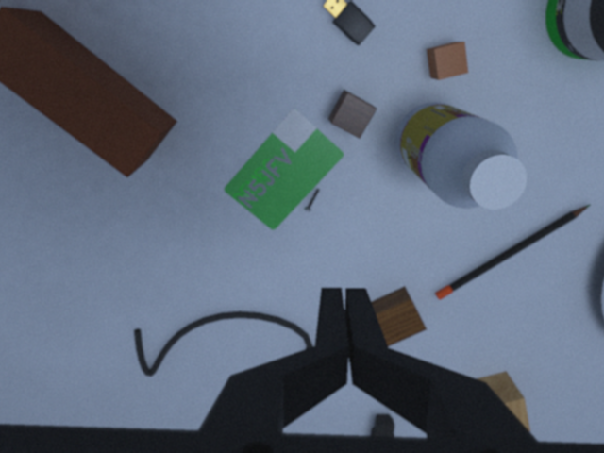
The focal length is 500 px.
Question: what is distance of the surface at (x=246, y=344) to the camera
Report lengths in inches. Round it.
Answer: 18

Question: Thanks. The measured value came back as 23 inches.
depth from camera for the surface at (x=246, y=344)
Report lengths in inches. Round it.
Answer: 23

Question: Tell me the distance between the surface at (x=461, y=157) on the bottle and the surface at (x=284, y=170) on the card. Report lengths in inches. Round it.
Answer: 8

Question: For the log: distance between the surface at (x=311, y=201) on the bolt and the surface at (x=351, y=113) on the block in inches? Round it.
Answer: 4

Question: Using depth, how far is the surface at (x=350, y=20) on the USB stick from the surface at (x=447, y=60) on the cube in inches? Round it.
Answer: 4

